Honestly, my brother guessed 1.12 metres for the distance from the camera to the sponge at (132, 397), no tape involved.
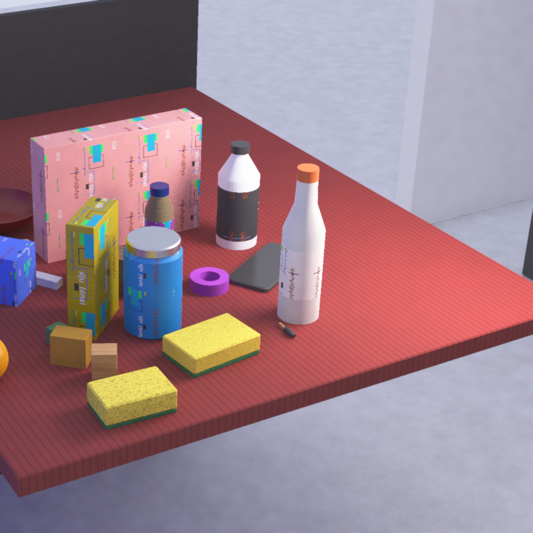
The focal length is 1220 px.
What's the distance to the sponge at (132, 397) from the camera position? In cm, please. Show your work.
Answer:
Real span ≈ 10.9 cm
Edge pixels: (90, 408), (174, 387)
Apparent span = √((174 − 90)² + (408 − 387)²) = 87 px
Distance from the camera = focal length × real span / apparent span = 1220 × 10.9 / 87 = 152.9 cm
